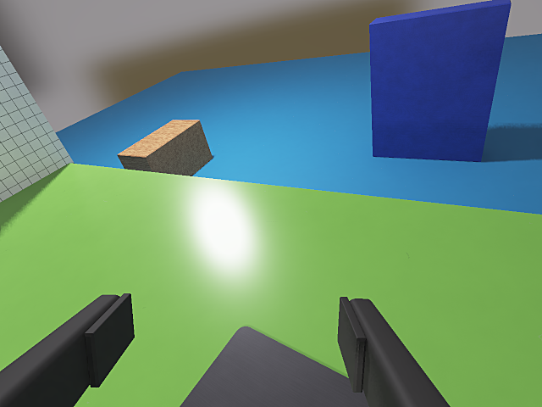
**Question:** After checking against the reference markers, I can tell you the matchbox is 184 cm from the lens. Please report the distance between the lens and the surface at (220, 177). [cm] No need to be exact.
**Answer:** Maybe 219 cm.

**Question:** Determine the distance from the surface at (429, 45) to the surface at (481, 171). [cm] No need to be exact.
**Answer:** Straight line: 69 cm.

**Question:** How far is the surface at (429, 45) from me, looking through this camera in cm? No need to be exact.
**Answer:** Close to 152 cm.

